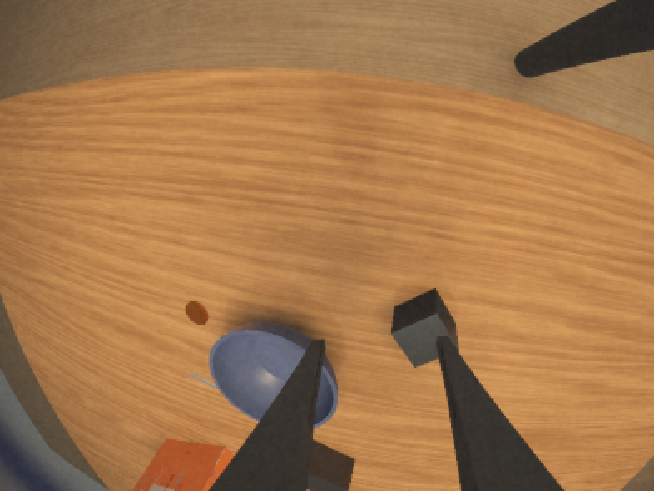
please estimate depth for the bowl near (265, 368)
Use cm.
Roughly 26.3 centimeters from the viewpoint.
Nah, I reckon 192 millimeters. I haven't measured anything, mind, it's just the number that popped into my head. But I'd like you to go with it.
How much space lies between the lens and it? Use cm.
About 26.3 centimeters.
